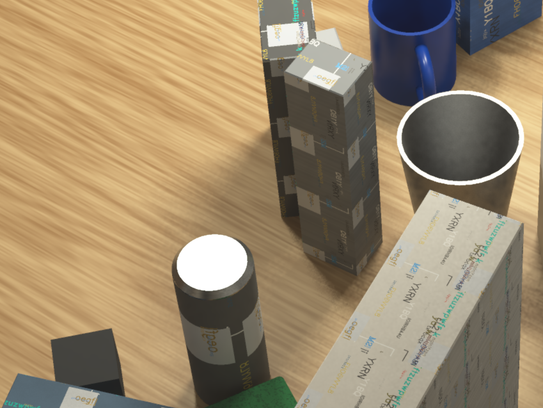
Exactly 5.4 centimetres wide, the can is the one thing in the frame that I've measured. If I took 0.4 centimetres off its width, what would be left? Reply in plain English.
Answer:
It works out to 5 centimetres.
